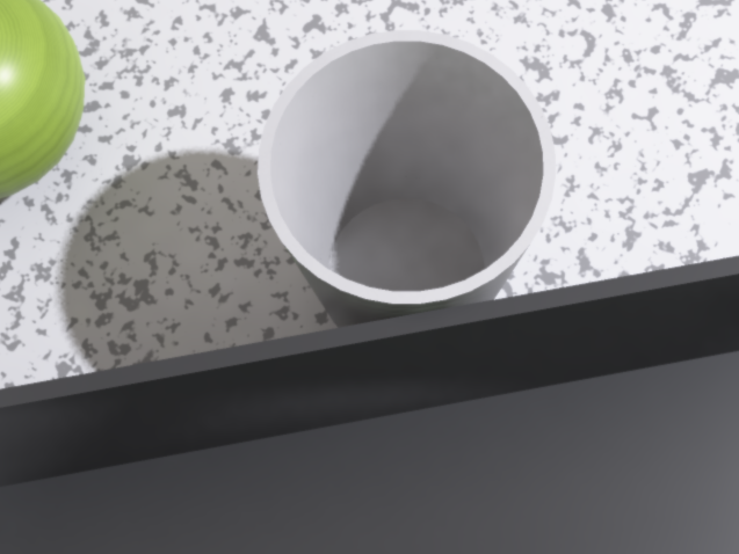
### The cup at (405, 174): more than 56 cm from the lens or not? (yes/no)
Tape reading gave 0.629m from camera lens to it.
Yes

